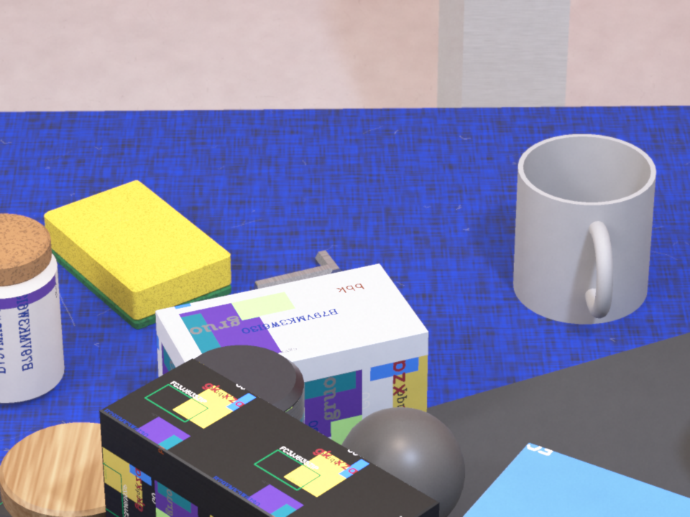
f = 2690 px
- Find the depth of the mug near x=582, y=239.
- 1.59 m
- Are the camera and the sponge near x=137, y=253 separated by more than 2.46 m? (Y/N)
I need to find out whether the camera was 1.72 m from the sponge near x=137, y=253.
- N
